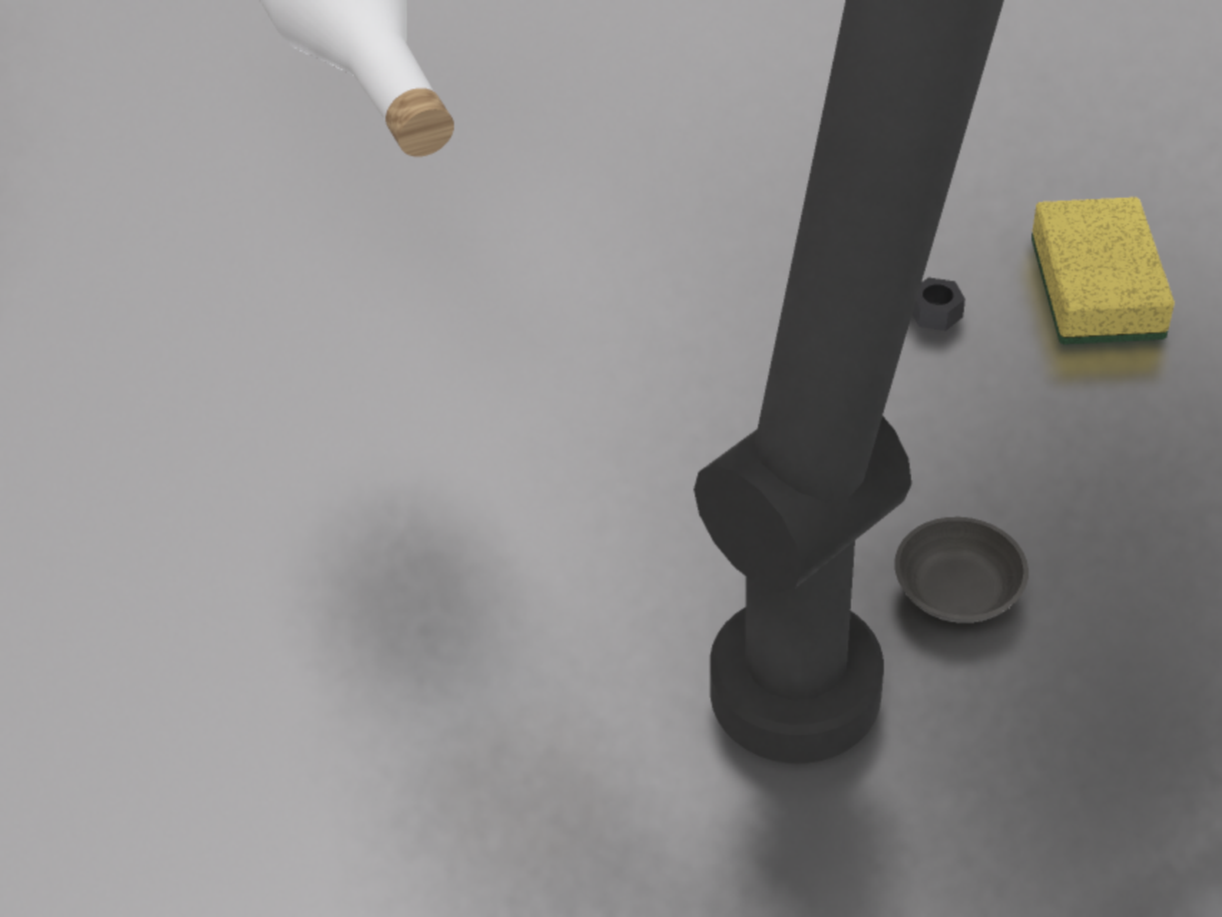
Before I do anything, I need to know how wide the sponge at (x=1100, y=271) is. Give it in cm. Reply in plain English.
The true width of the sponge at (x=1100, y=271) is 8 cm.

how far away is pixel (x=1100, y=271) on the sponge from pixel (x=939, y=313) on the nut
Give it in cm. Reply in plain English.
Pixel (x=939, y=313) on the nut and pixel (x=1100, y=271) on the sponge are 11.1 cm apart.

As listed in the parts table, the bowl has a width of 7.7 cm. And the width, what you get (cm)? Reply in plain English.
For the bowl, the width is 7.7 cm.

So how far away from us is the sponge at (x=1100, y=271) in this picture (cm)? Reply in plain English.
The sponge at (x=1100, y=271) is at a depth of 125.4 cm.

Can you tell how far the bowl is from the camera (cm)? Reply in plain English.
Relative to the camera, the bowl sits at a depth of 111.9 cm.

